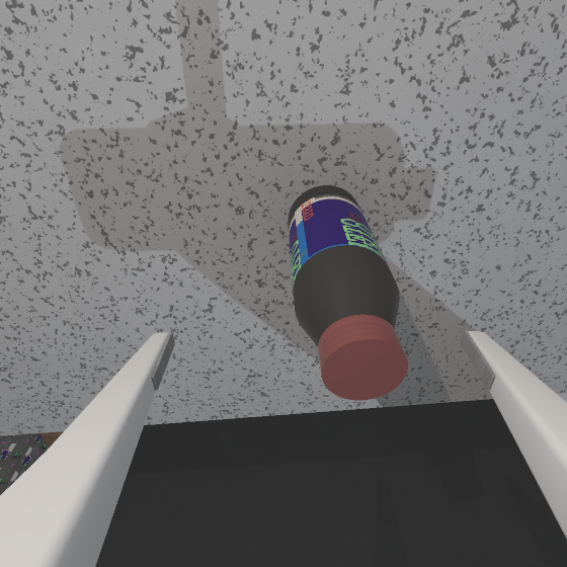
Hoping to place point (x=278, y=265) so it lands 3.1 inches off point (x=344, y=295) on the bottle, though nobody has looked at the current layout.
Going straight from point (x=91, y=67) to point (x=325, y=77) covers 4.6 inches.
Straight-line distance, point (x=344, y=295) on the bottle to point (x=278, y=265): 4.6 inches.
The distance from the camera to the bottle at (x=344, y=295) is 5.7 inches.
